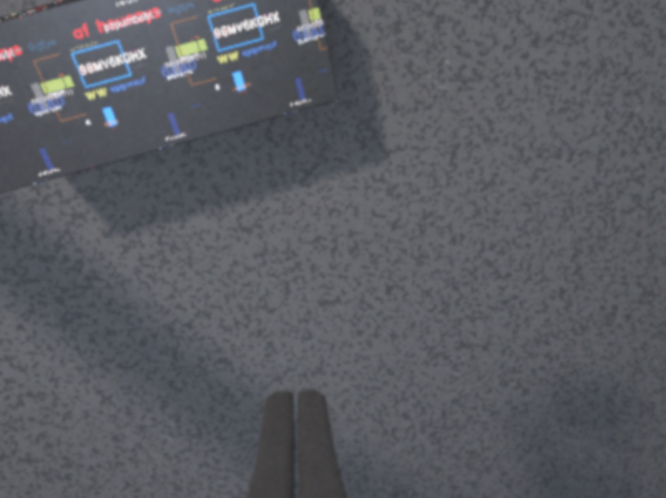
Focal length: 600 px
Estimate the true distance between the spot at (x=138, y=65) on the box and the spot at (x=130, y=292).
Looks like 0.215 m.
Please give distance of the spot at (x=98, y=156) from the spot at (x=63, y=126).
~0.024 m
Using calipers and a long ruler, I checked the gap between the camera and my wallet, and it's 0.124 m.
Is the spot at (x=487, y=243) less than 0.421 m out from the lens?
No.
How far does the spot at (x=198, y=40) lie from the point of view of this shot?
Roughly 0.318 m from the viewpoint.
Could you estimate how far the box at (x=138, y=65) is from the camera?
Estimated at 0.318 m.
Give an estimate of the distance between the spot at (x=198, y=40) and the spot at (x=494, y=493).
Somewhere around 0.568 m.
